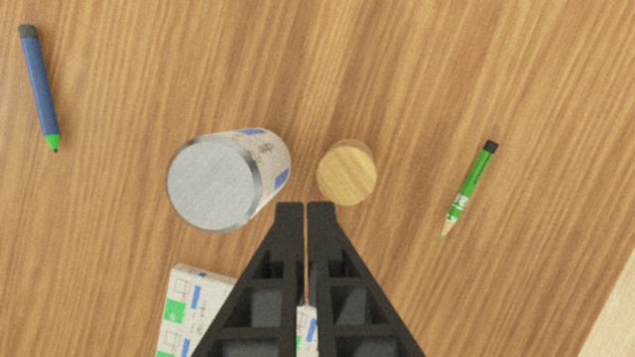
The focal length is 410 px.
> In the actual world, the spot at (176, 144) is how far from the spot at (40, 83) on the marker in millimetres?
136 millimeters
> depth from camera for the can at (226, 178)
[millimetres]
262 millimeters
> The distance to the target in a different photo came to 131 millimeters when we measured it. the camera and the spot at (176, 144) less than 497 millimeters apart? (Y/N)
Y
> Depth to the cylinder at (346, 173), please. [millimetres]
299 millimeters
